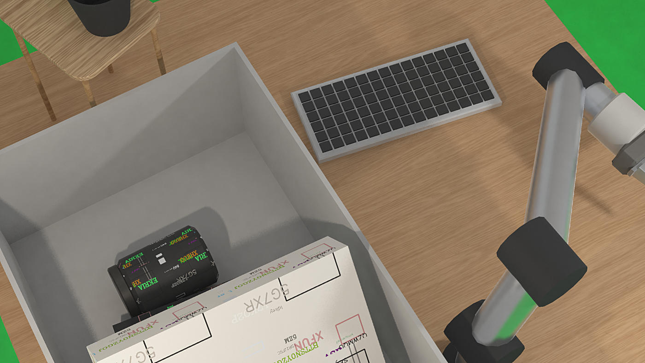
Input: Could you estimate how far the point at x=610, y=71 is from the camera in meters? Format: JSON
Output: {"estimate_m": 2.59}
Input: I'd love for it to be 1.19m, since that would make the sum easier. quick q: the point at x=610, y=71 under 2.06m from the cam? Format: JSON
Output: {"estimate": false}
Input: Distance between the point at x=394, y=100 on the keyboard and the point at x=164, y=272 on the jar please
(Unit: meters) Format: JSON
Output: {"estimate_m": 0.46}
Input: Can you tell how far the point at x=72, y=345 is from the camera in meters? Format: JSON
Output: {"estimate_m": 1.47}
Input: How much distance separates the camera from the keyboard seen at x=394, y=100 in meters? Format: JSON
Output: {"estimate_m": 1.65}
